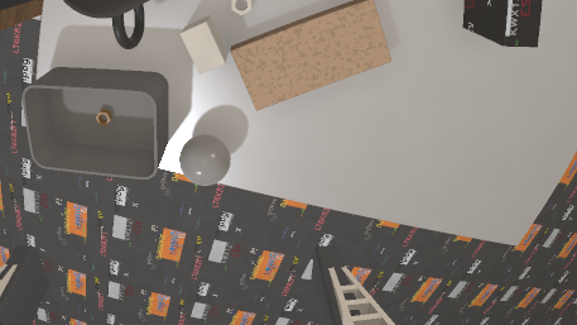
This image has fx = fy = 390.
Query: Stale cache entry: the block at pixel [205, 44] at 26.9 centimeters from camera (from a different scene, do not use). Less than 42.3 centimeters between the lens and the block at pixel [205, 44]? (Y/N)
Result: Y
